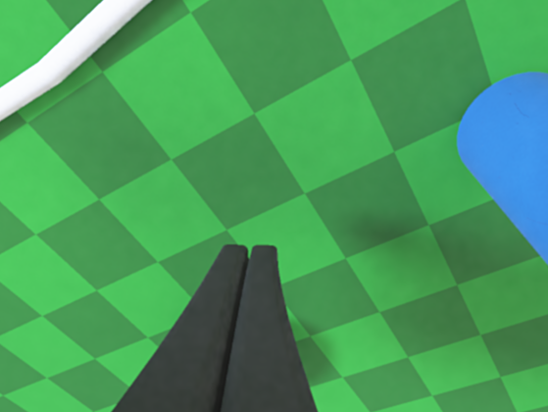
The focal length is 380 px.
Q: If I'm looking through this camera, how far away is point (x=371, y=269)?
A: It's about 0.141 meters away.
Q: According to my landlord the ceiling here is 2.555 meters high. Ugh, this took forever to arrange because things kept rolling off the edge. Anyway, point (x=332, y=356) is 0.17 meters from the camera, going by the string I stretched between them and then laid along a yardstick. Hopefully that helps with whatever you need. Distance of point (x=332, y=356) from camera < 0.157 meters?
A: no
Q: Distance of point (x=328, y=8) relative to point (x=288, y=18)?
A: It comes to 0.011 meters.
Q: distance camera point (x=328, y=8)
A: That's 0.095 meters.
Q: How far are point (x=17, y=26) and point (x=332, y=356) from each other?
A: Straight line: 0.164 meters.
